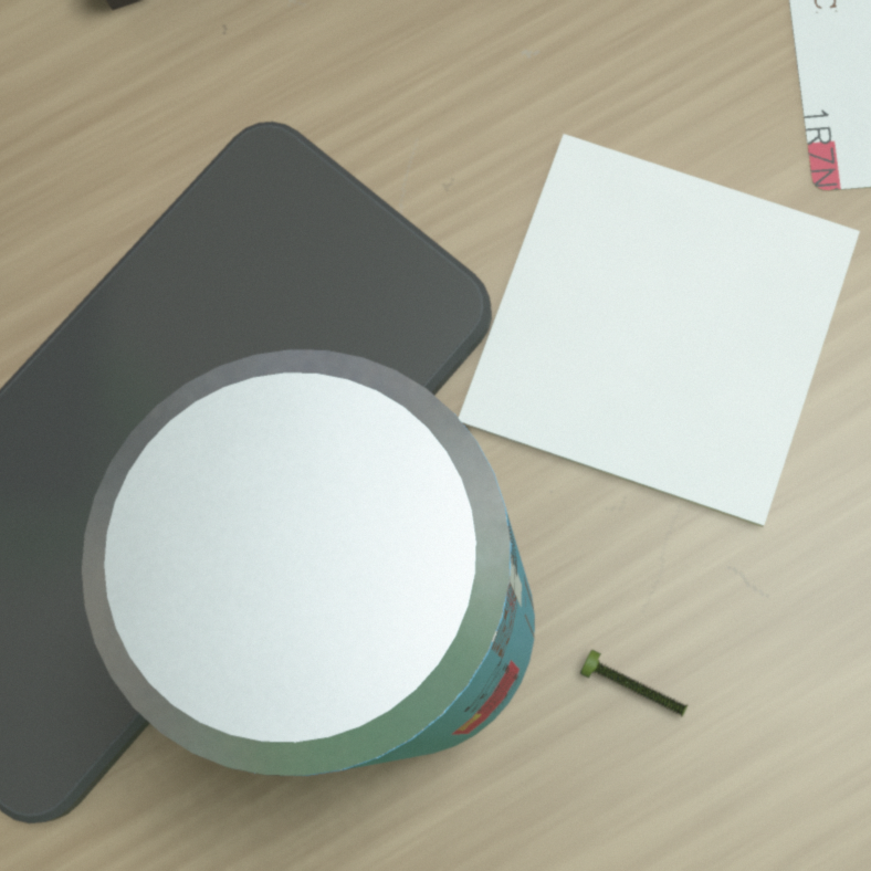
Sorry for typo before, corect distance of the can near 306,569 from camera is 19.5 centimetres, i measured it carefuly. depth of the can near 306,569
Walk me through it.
Depth = 19.5 cm (as stated)
No estimate is needed, so the answer is 19.5 cm.
